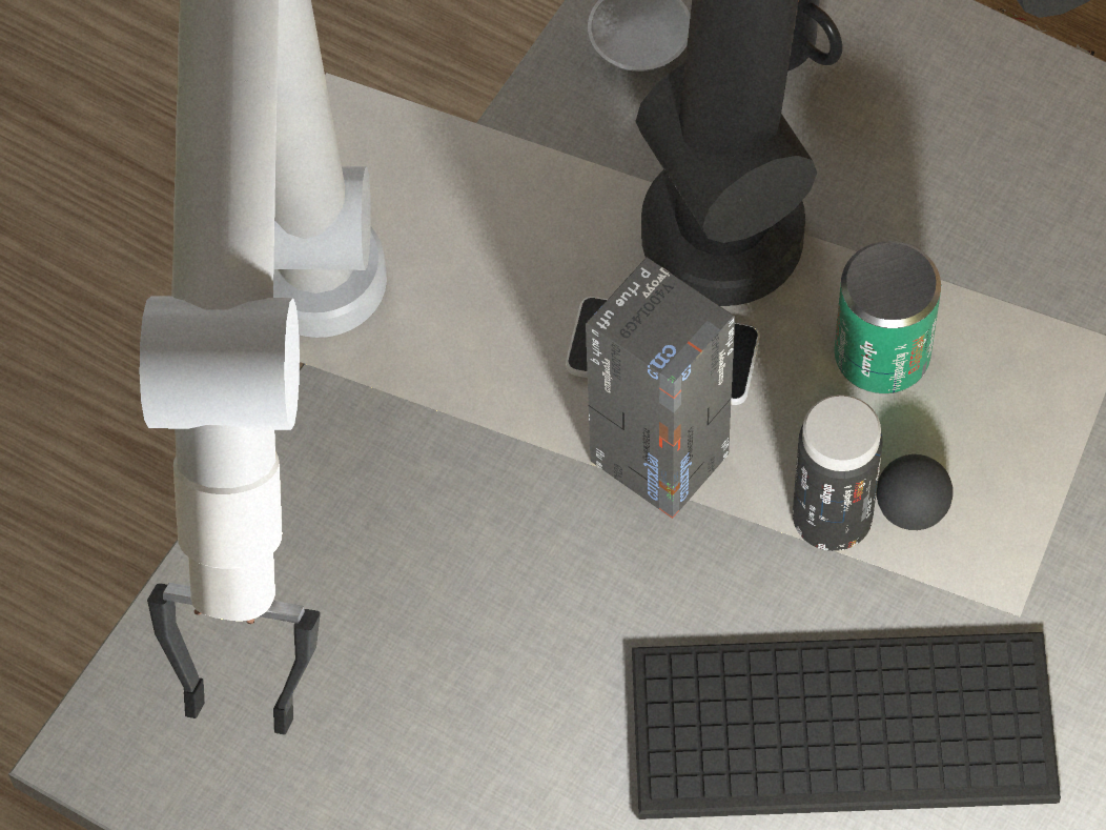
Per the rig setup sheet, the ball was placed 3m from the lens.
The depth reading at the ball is 3m.
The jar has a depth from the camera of 2.91m.
